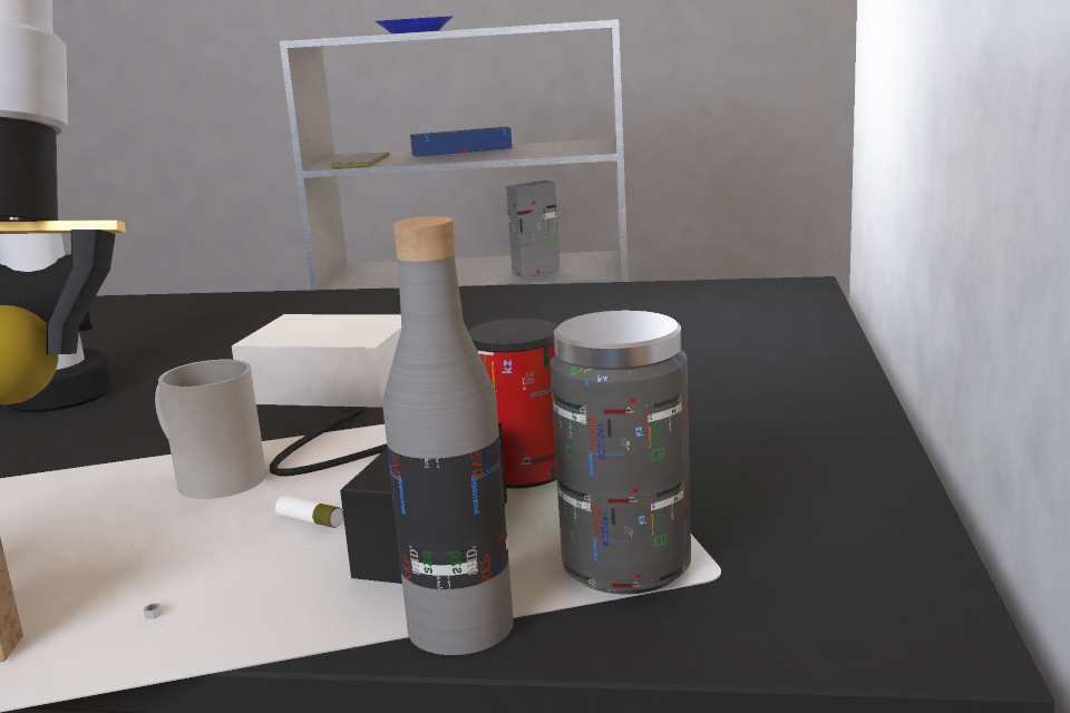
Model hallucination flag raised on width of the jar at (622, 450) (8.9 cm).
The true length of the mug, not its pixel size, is 10.9 cm.
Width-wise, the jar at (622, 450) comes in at 7.6 cm.
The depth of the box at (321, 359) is 96.9 cm.
